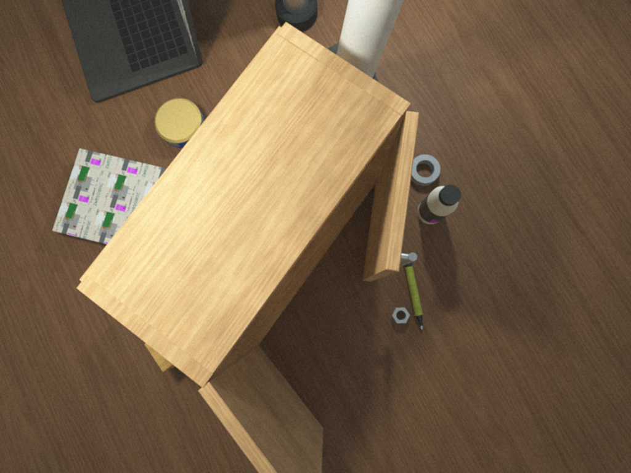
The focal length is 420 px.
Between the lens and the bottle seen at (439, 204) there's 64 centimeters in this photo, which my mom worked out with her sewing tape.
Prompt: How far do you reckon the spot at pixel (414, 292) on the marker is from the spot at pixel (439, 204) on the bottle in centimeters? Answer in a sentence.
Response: It comes to 16.5 cm.

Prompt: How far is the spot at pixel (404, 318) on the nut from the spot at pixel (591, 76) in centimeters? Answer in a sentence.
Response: I get 56.7 cm.

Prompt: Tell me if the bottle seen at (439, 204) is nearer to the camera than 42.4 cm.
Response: nope

